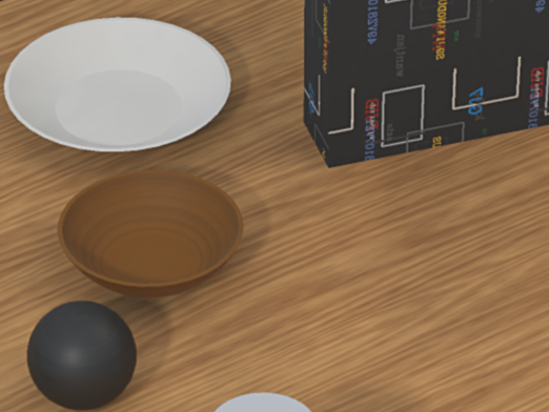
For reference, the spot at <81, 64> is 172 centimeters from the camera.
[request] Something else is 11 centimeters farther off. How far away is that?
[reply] 183 centimeters
